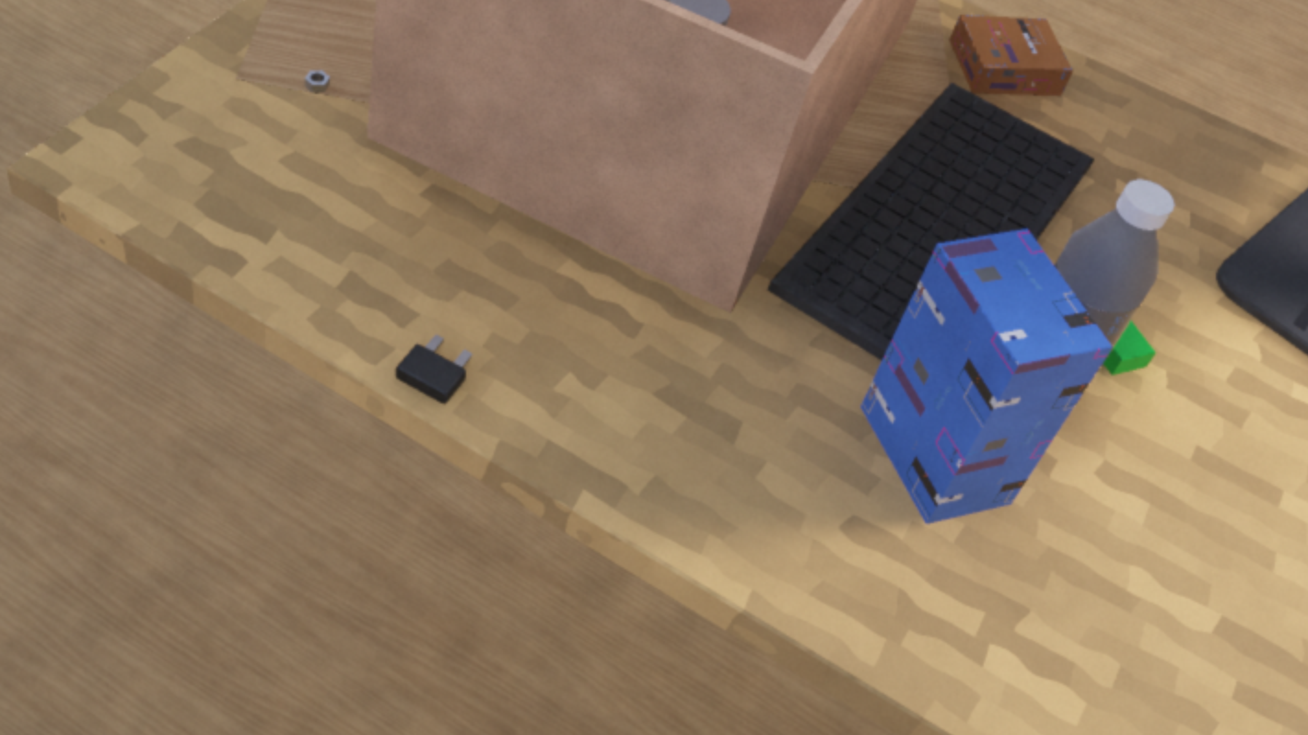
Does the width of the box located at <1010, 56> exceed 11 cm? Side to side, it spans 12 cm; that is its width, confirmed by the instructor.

yep

